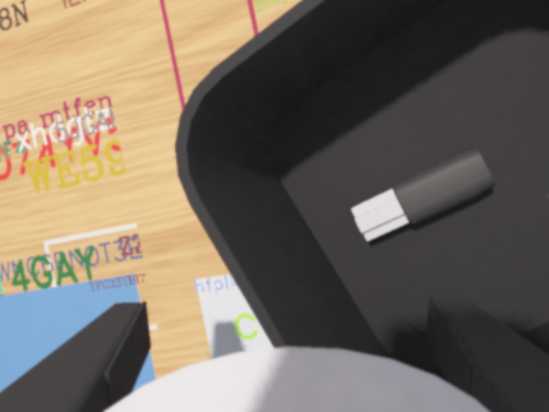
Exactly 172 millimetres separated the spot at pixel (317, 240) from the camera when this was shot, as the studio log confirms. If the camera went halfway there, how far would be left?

86 millimetres

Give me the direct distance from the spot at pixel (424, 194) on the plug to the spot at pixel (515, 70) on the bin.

48 millimetres

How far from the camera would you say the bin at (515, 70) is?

146 millimetres

